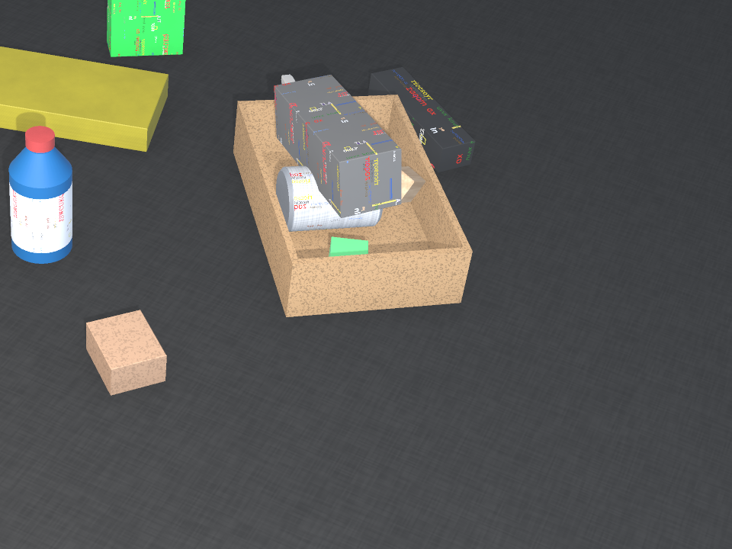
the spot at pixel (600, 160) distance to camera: 1.88 metres
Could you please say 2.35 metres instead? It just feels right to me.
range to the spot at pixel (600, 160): 1.88 metres
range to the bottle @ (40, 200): 1.53 metres
